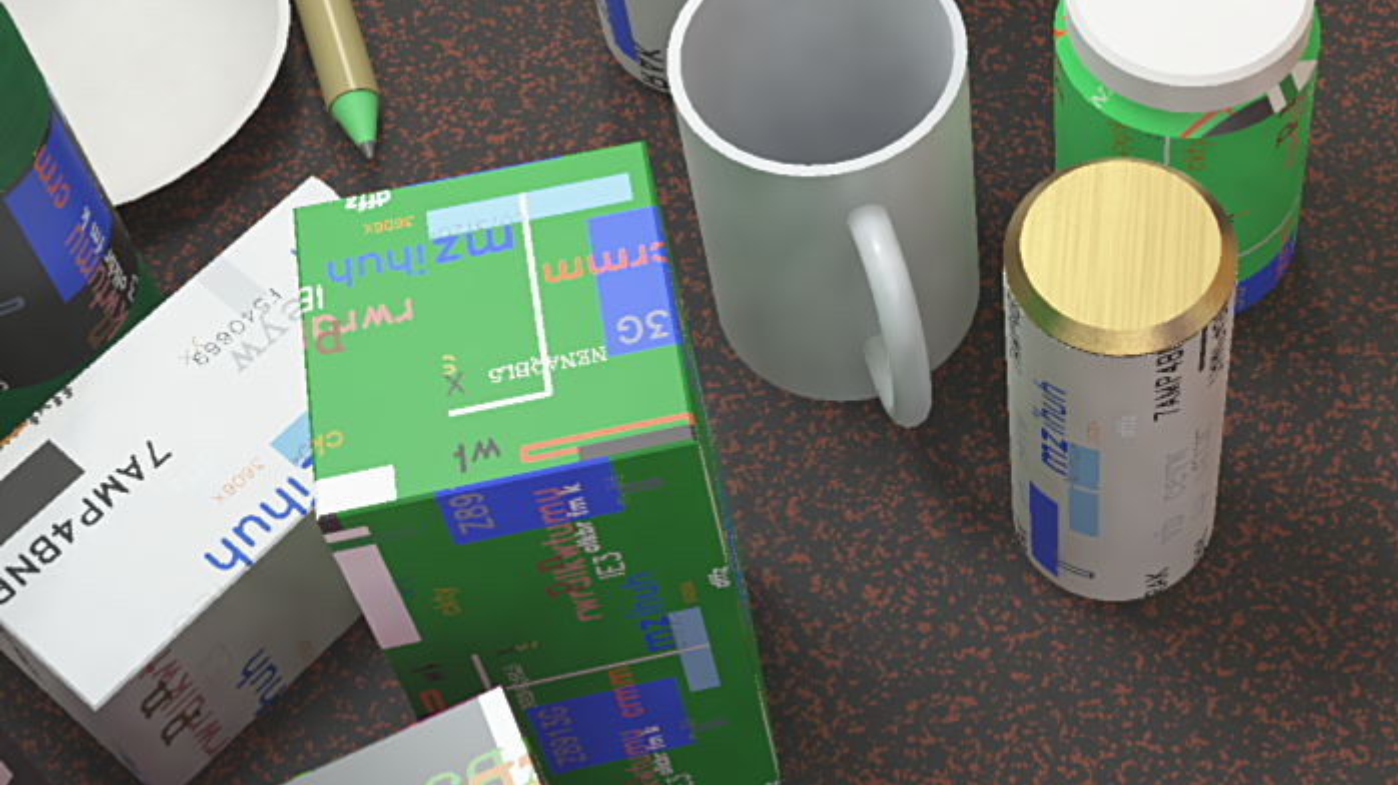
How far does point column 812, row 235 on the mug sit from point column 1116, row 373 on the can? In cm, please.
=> 10.4 cm.
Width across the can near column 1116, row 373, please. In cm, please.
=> 5.1 cm.
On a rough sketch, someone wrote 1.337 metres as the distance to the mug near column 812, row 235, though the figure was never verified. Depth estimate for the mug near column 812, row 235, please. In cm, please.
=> 65.1 cm.
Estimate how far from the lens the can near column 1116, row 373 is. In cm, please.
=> 58.3 cm.
